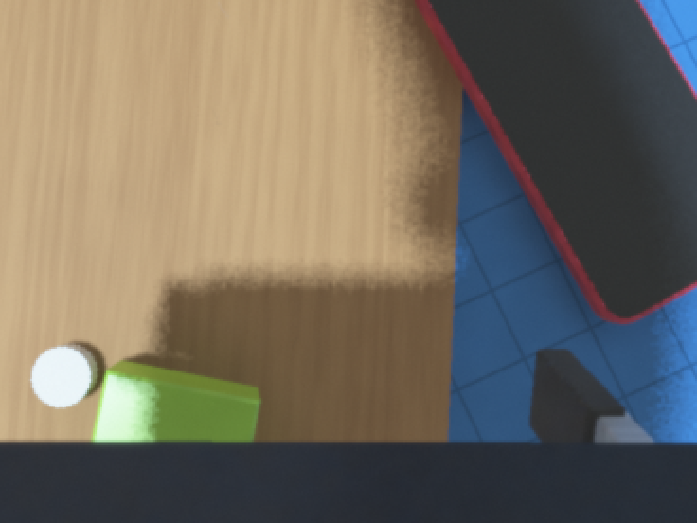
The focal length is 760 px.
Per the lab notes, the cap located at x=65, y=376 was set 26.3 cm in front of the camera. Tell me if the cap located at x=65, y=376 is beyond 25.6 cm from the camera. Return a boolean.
true
